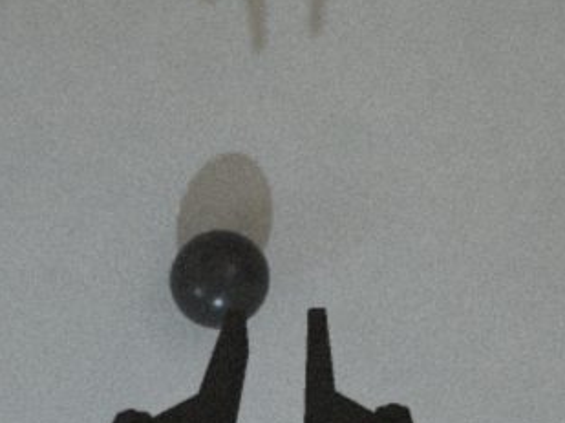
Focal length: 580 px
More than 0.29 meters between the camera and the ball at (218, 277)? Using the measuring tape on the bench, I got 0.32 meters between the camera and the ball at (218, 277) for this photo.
Yep.

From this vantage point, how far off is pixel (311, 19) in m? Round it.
In camera coordinates, pixel (311, 19) has a depth of 0.39 meters.

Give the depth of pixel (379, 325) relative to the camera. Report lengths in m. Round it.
The distance between the lens and pixel (379, 325) is 0.41 meters.

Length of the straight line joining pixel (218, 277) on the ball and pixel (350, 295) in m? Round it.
In the real scene, pixel (218, 277) on the ball and pixel (350, 295) are separated by 0.12 meters, point to point.

